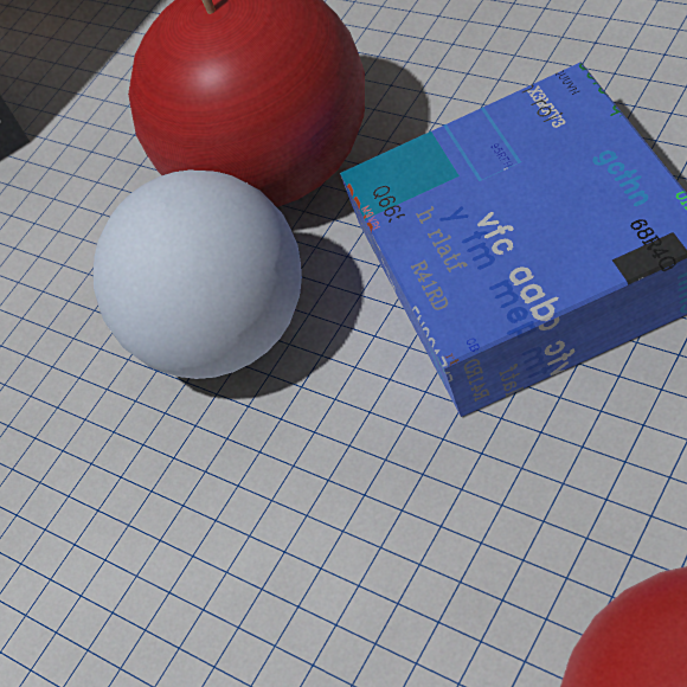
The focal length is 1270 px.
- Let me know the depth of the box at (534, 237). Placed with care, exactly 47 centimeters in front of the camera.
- 47 centimeters
